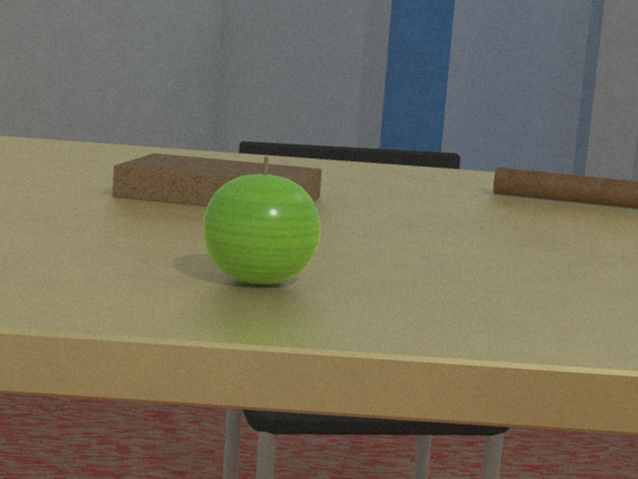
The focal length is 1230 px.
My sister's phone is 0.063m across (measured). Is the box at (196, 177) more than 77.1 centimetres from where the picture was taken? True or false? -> true
